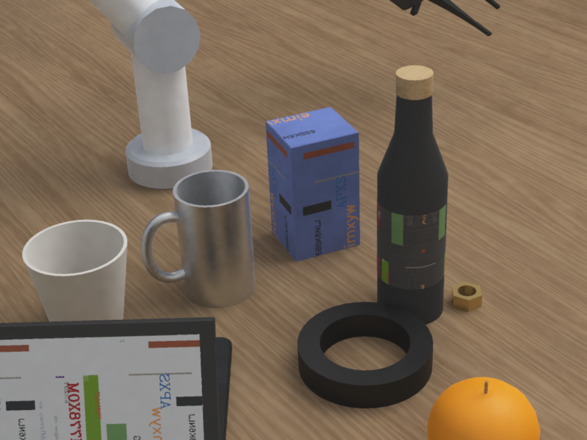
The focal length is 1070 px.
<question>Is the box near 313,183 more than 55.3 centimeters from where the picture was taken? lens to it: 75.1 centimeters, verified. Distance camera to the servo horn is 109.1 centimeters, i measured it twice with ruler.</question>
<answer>Yes.</answer>
